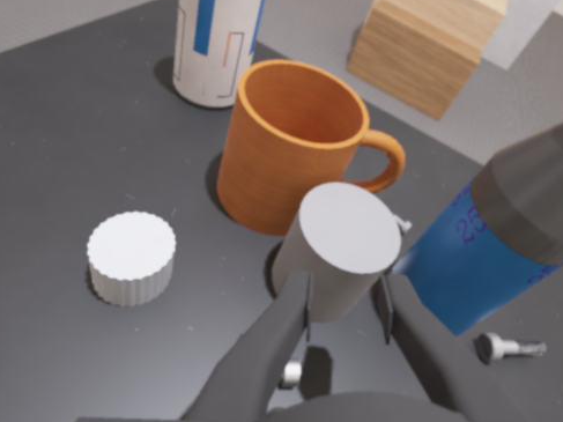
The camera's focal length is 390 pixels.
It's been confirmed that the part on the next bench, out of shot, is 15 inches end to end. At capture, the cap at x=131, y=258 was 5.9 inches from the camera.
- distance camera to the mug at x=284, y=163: 6.2 inches
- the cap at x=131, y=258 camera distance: 5.9 inches
